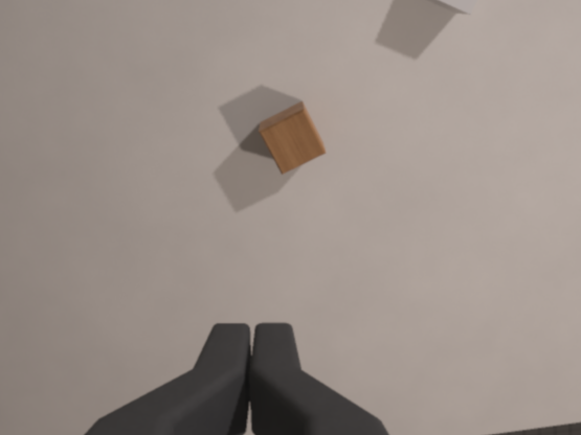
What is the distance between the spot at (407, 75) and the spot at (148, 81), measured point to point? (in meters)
0.139 m.
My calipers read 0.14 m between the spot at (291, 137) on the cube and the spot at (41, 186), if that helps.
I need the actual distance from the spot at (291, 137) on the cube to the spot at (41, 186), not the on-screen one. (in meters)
0.14 m.
